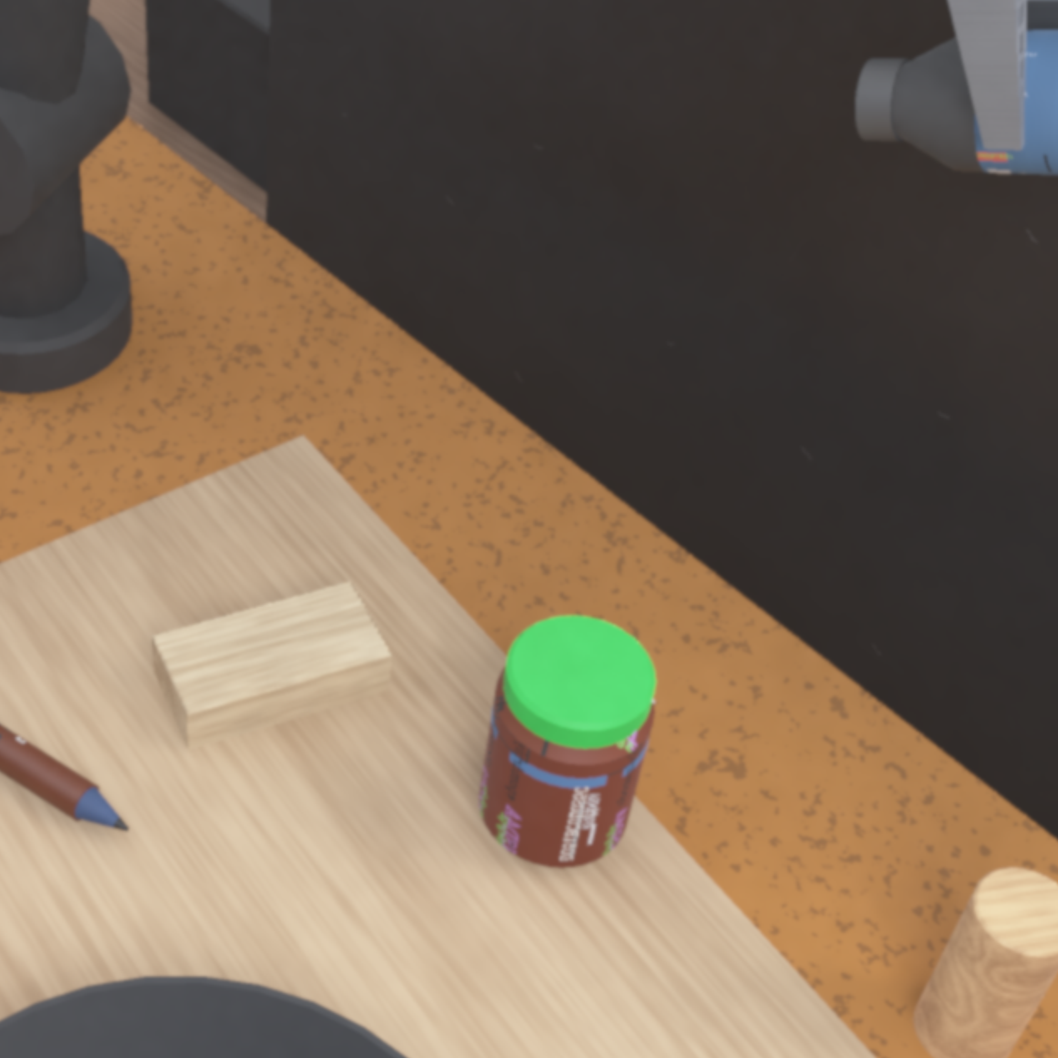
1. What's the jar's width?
6 cm
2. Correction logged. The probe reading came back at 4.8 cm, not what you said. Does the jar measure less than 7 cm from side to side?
yep
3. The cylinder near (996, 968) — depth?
54.5 cm
